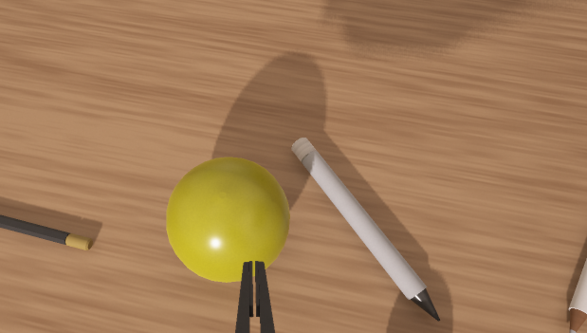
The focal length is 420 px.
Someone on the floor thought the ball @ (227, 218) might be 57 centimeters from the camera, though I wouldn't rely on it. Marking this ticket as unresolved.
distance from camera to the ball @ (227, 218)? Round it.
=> 20 centimeters
